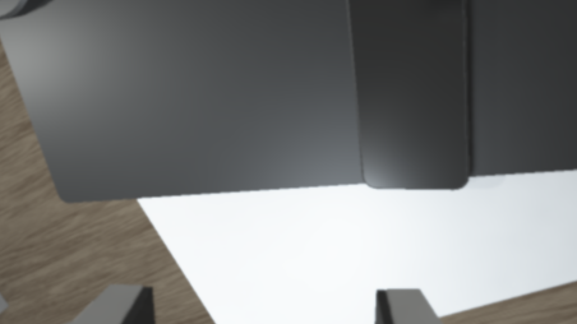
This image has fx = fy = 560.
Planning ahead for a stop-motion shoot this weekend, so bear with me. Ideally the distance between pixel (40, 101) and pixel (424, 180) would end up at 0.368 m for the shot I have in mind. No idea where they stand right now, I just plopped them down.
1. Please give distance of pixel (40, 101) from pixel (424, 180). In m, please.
About 0.321 m apart.
